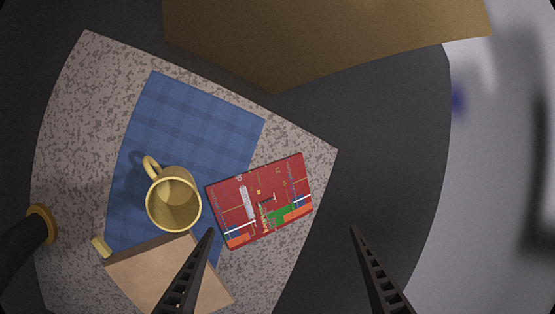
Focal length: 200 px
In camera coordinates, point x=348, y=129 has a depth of 140.2 cm.
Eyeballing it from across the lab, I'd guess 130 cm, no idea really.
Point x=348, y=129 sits 140.2 cm from the camera.
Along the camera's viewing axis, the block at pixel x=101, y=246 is 23.6 cm out.
